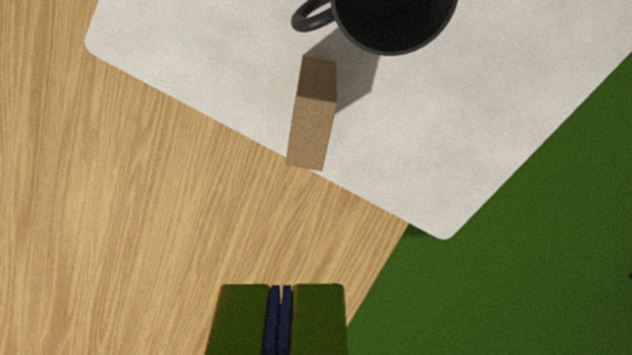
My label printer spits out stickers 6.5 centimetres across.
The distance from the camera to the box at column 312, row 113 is 39.3 centimetres.
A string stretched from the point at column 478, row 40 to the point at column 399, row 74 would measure 7.6 centimetres.
